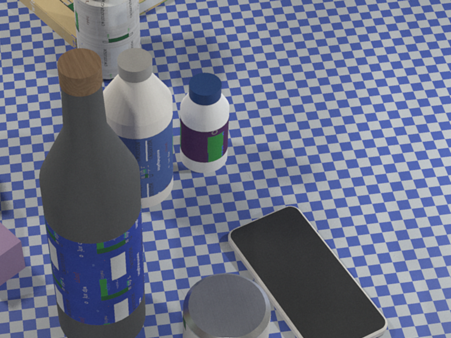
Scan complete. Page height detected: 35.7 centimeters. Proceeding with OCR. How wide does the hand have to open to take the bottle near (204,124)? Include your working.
Distance ≈ 107.7 cm
Opposite edges: (180, 121), (228, 123)
Span in the image = √((228 - 180)² + (123 - 121)²) = 48 px
Focal length ≈ 1160 px
Real span = distance × span in the image / focal length = 107.7 × 48 / 1160 = 4.5 cm
